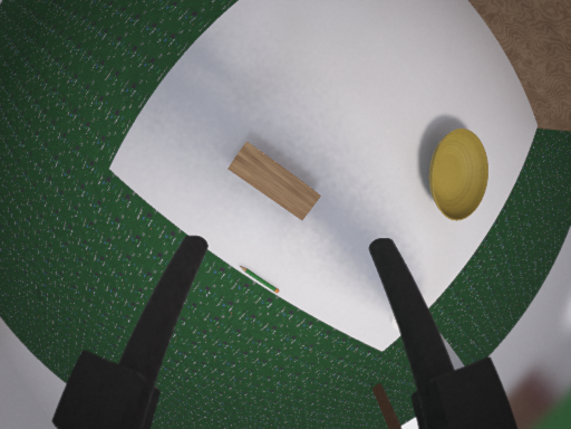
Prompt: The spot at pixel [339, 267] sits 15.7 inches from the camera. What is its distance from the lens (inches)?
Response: 15.7

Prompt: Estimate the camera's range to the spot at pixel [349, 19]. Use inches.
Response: 10.9

